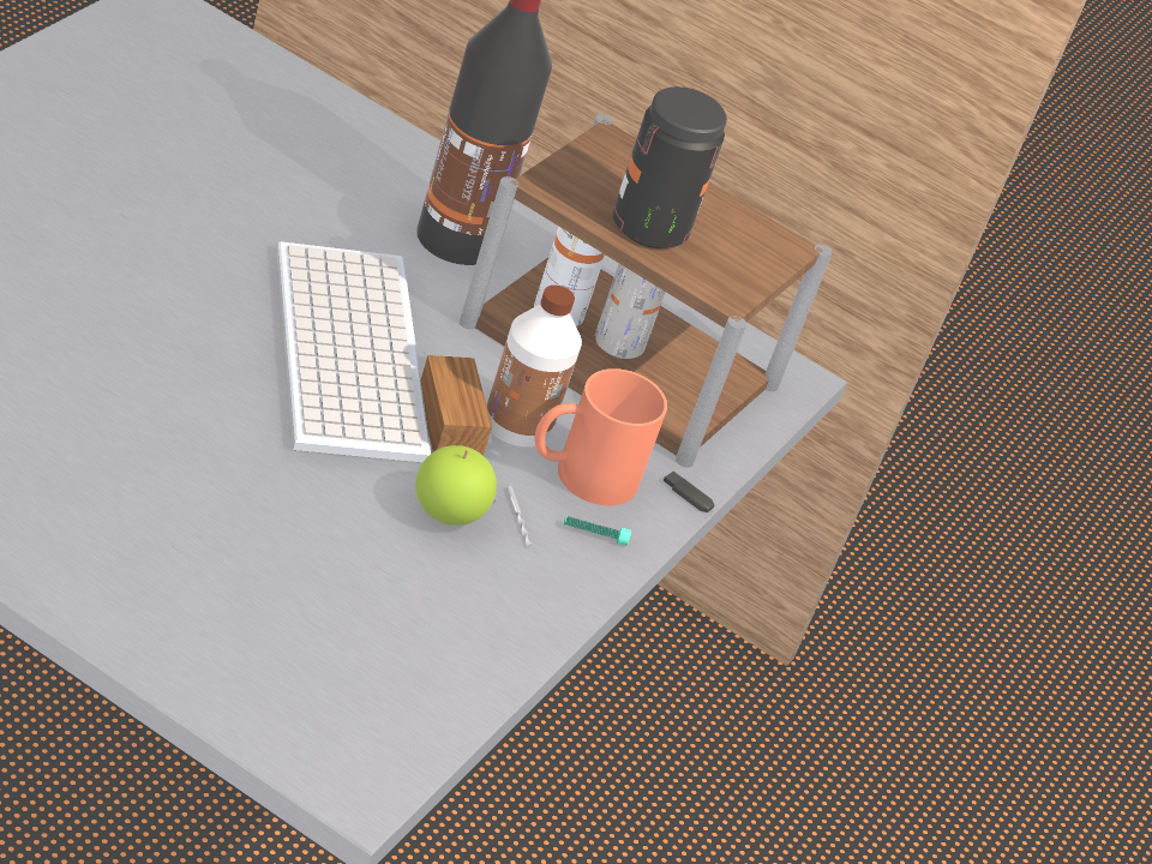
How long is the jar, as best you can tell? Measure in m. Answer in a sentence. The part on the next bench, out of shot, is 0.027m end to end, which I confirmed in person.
The longest visible dimension of the jar is 0.16m.
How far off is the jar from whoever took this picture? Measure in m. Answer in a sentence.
The depth of the jar is 2.47m.
